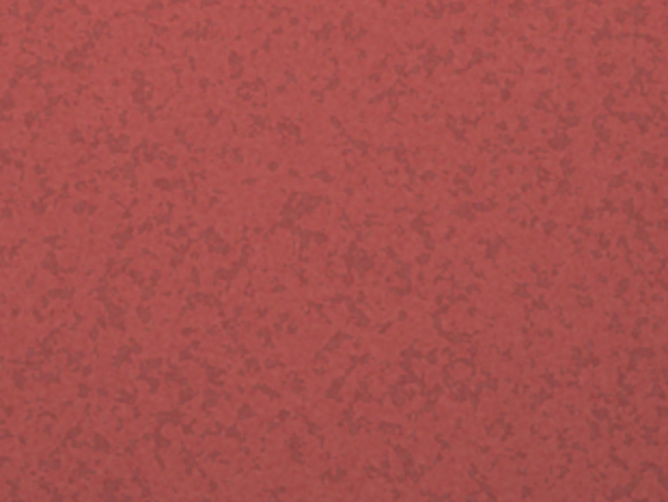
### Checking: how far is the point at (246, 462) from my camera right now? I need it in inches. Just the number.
6.7

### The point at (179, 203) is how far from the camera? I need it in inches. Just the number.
7

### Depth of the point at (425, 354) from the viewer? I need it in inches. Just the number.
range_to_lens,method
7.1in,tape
7.1

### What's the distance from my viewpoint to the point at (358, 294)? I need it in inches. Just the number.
7.1

